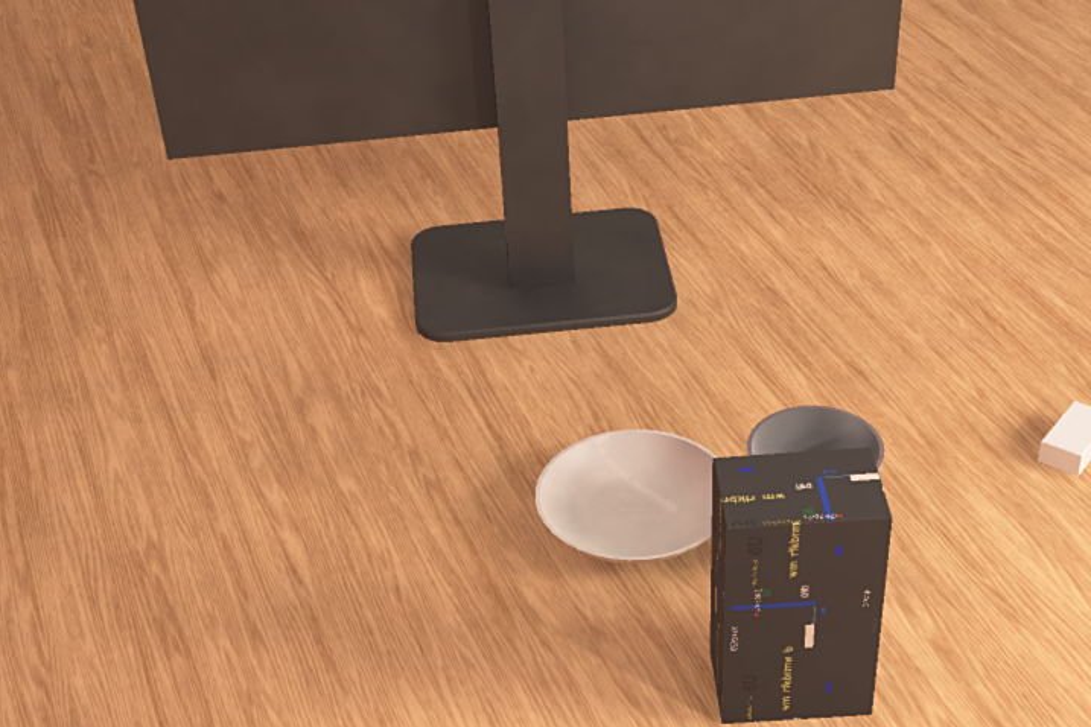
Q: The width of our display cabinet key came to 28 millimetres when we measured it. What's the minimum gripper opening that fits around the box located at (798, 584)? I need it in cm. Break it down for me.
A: Distance ≈ 102.7 cm
Edges: (710, 584), (884, 586)
Apparent size = √((884 - 710)² + (586 - 584)²) = 174 px
Focal length ≈ 1720 px
Physical size = distance × apparent size / focal length = 102.7 × 174 / 1720 = 10.4 cm
